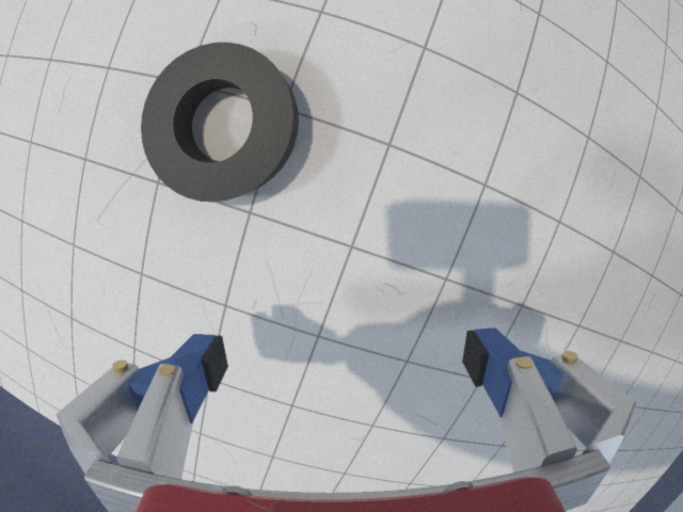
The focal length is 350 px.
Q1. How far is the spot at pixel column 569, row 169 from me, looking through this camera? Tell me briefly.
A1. 141 mm from the camera.

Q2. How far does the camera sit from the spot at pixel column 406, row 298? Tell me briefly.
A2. Depth: 158 mm.

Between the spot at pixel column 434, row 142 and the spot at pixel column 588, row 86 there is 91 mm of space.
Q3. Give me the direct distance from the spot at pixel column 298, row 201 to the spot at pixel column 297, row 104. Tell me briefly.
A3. Straight line: 41 mm.

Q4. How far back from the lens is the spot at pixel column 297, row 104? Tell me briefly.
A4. 134 mm from the camera.

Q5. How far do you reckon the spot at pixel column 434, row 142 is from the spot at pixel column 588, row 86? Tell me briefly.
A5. Straight line: 91 mm.

